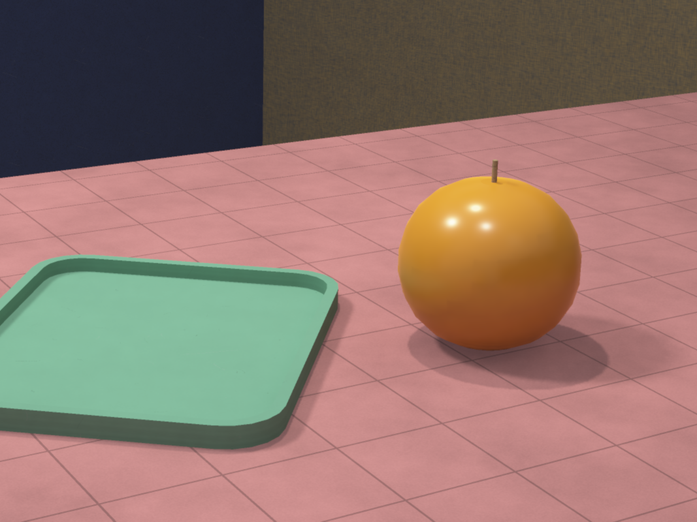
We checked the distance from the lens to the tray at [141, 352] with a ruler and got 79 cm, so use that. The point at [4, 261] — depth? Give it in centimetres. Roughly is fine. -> Relative to the camera, the point at [4, 261] sits at a depth of 92 cm.
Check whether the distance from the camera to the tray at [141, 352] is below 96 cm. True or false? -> true
